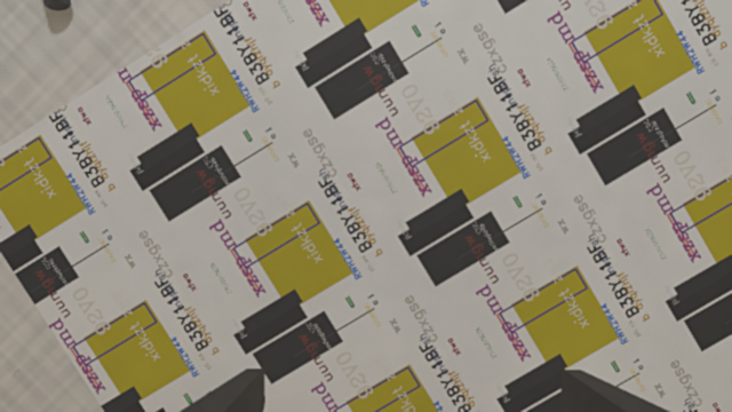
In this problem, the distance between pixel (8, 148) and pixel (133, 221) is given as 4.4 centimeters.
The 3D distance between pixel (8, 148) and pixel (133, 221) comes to 4.4 centimeters.
